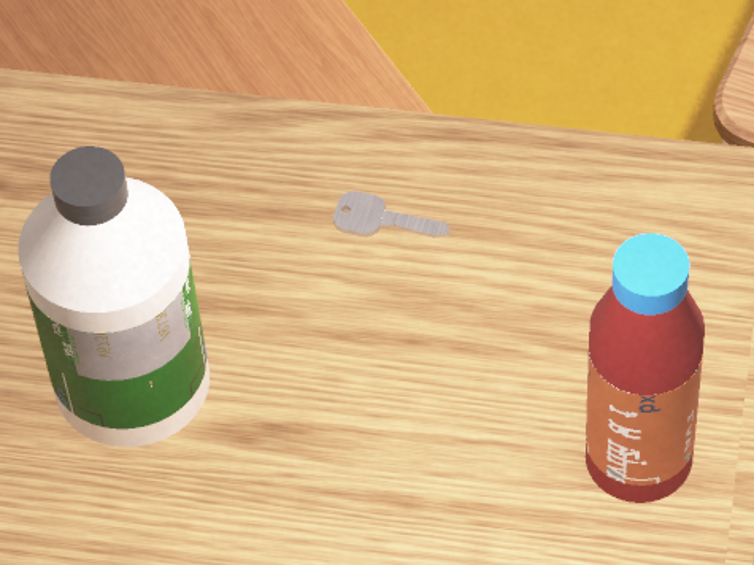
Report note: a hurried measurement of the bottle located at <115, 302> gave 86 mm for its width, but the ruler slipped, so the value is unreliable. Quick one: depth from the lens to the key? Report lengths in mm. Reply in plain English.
It's about 1312 mm away.

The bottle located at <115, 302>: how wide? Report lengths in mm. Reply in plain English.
Just about 67 mm.

